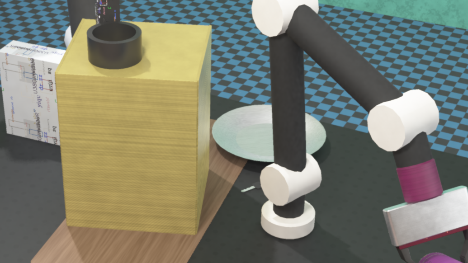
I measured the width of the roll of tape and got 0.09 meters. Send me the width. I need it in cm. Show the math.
Physical span = 9.0 cm (given)
So the width is 9.0 cm.
